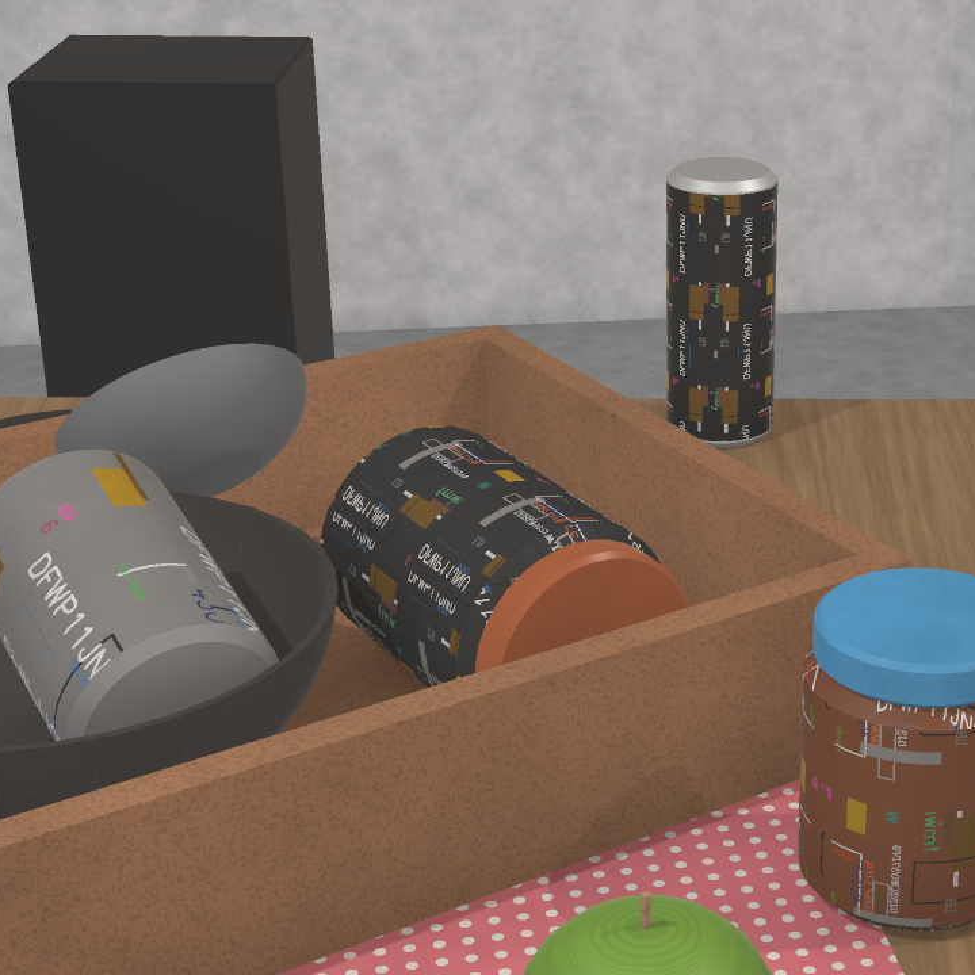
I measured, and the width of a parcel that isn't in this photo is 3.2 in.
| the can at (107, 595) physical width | 2.8 in |
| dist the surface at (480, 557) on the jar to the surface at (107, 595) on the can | 4.9 in |
